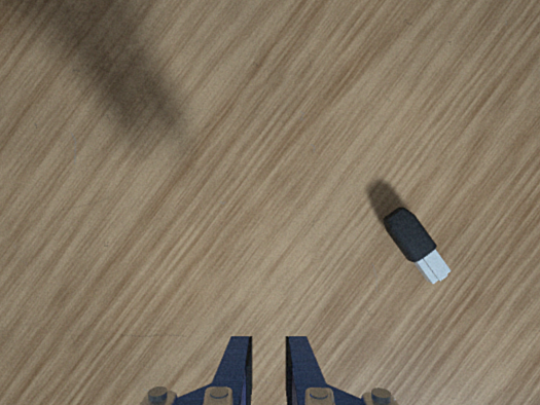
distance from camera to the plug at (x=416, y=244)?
Around 7.4 inches.

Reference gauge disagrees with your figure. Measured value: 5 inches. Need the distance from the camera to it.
I'll go with the given 5 inches.

